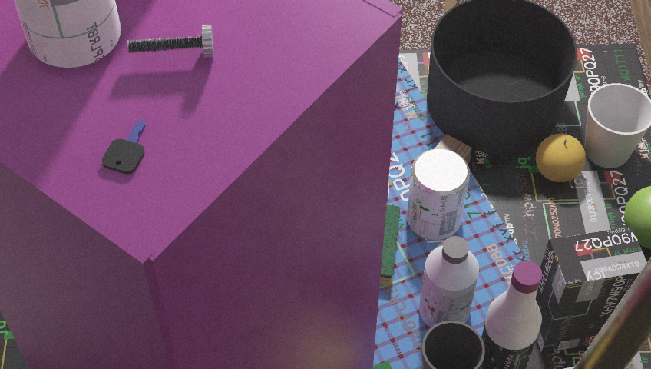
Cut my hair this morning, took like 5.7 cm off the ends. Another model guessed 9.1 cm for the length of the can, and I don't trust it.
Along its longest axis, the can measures 12.3 cm.
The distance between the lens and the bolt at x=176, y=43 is 77 cm.
